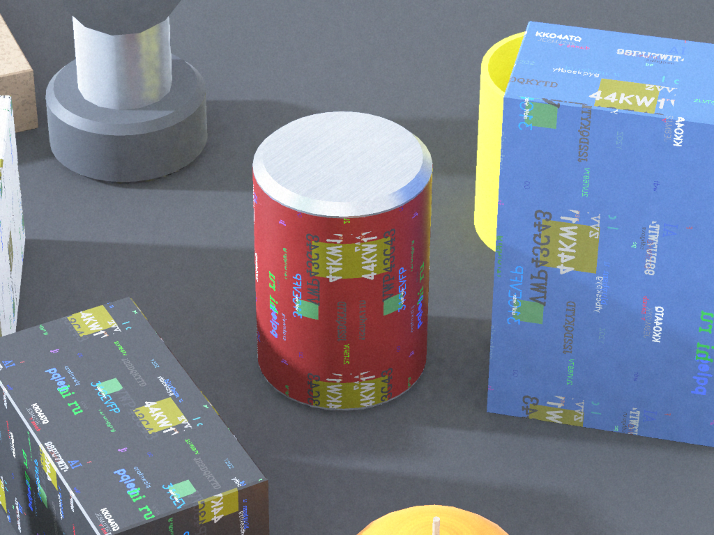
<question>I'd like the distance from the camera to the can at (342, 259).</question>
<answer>About 93.7 cm</answer>
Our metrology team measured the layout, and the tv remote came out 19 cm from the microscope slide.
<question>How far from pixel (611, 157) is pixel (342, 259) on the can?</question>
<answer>About 11.8 cm</answer>
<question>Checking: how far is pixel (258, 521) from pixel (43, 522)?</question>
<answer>About 8.9 cm</answer>
